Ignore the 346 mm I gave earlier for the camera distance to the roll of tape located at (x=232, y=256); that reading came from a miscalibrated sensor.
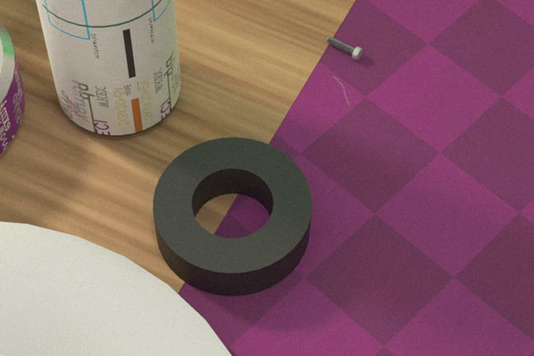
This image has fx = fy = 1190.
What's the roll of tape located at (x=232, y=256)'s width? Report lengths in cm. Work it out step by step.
Depth ≈ 46.2 cm
Edges: (153, 216), (310, 216)
Size in the image = 310 - 153 = 157 px
Actual size = depth * size in the image / focal length = 46.2 * 157 / 1190 = 6.1 cm
